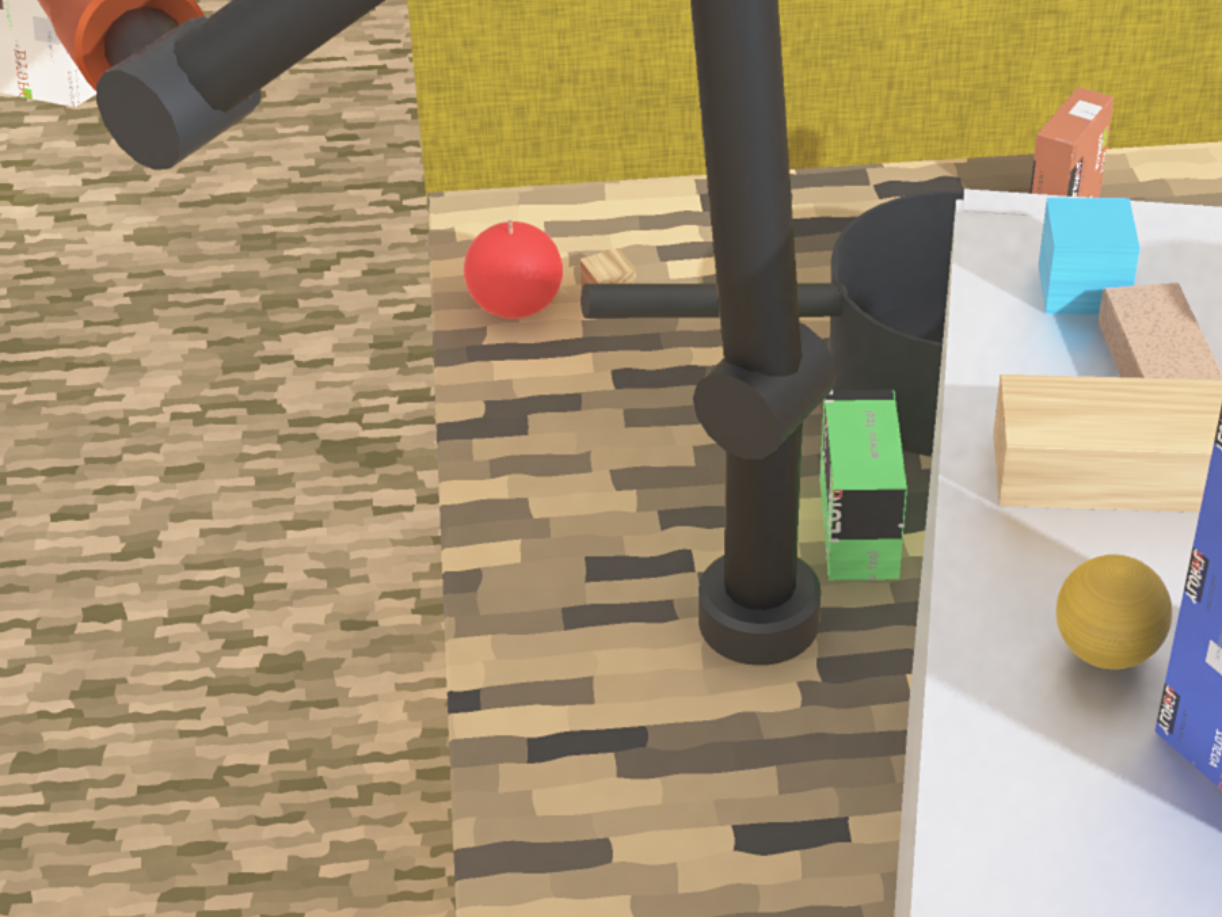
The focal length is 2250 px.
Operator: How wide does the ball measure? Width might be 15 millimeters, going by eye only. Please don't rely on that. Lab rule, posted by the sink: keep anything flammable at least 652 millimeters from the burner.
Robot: Approximately 42 millimeters.
